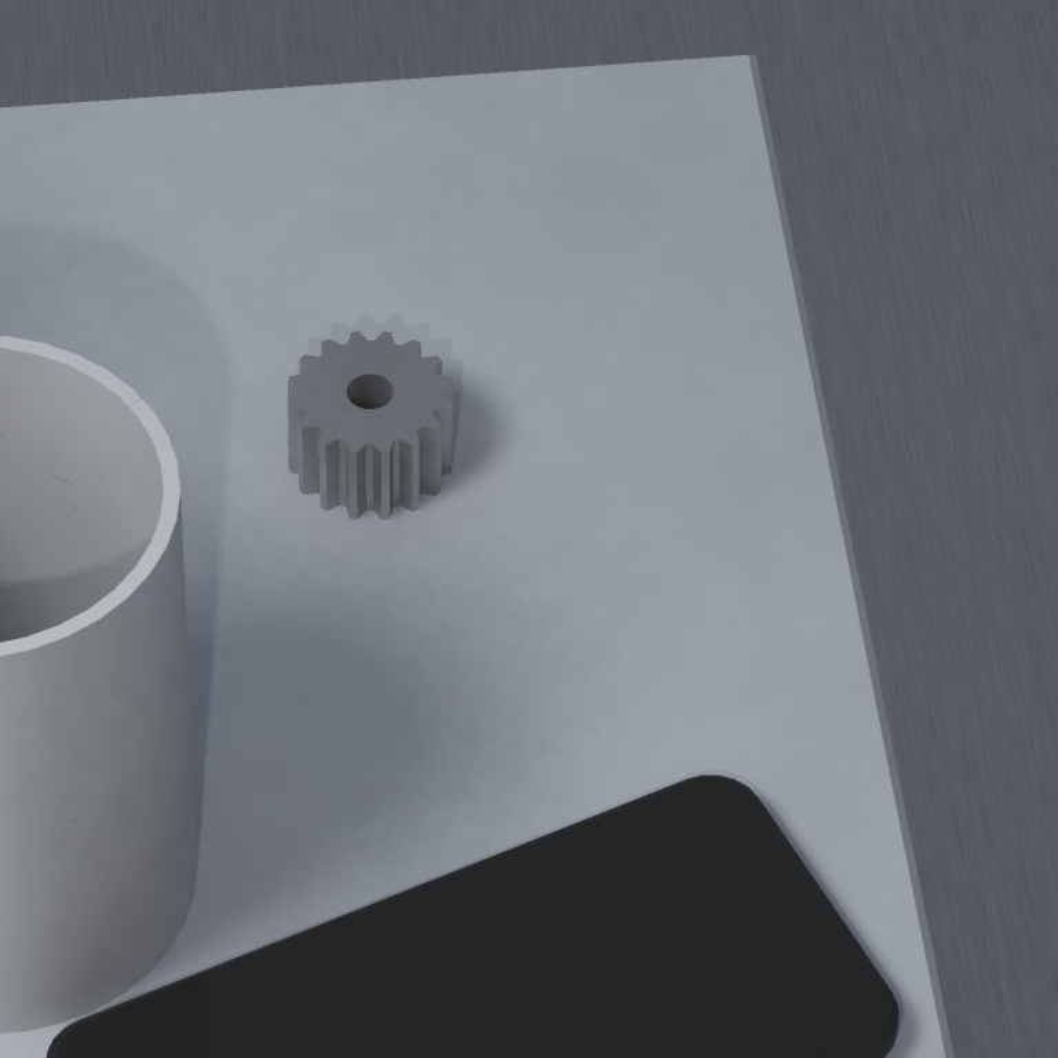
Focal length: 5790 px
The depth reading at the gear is 115.7 cm.
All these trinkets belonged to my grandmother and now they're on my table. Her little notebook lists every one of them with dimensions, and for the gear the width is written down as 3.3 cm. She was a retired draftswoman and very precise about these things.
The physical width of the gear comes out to 3.3 cm.
